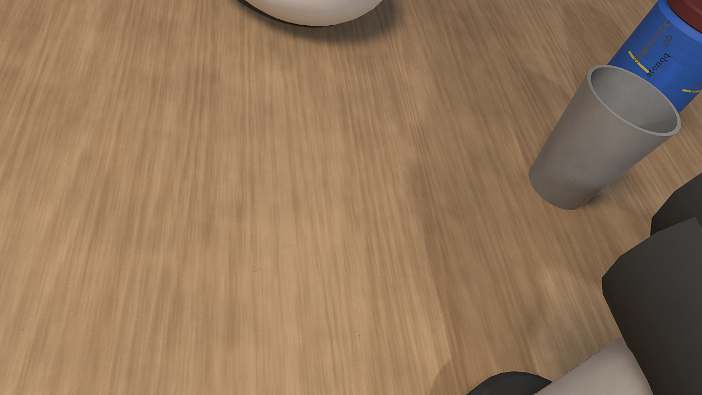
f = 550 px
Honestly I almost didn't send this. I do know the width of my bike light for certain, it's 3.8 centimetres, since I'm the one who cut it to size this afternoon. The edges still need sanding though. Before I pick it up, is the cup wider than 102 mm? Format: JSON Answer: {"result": false}
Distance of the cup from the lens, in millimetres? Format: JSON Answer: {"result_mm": 411}
